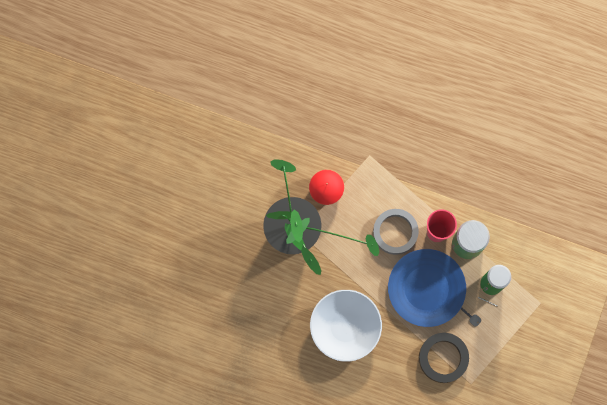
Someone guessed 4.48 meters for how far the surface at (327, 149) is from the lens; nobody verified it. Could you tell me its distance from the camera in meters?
About 4.17 meters
